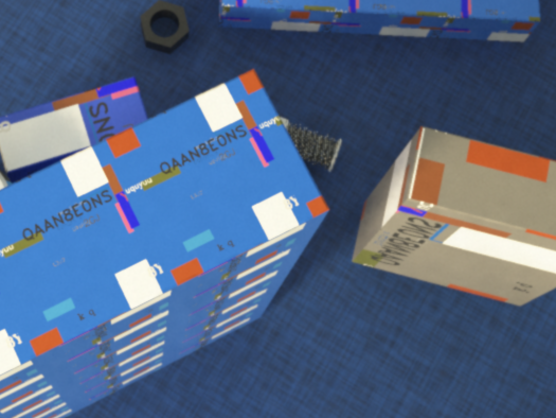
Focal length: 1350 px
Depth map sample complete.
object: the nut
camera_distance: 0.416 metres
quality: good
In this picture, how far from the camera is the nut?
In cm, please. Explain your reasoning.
Depth = 41.6 cm (from the question)
So the depth is 41.6 cm.
